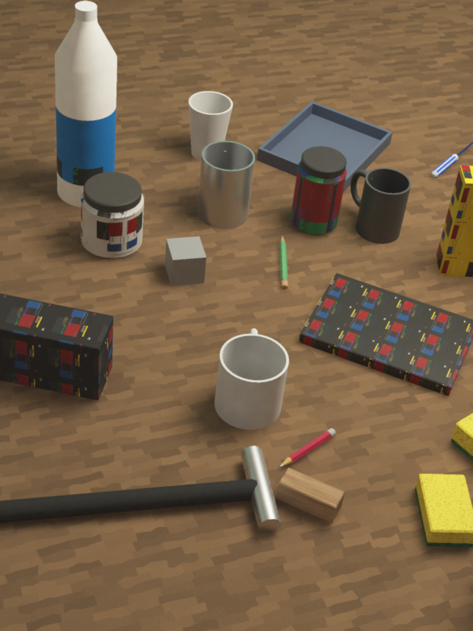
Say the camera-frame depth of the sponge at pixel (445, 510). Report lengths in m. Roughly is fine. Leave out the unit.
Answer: 1.3
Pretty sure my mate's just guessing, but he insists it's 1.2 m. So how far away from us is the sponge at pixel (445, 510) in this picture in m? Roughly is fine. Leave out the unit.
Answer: 1.3
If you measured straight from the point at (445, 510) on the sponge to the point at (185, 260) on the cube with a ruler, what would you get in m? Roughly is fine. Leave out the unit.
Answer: 0.5
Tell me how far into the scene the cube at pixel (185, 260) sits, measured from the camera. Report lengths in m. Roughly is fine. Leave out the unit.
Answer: 1.6
